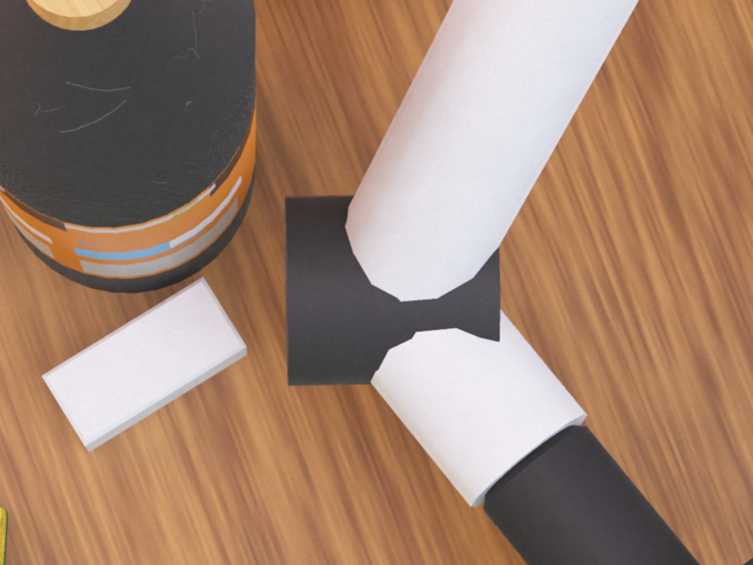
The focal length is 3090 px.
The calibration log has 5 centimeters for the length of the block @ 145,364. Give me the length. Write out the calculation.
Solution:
True size ~ 5.0 cm (given)
So the length is 5.0 cm.
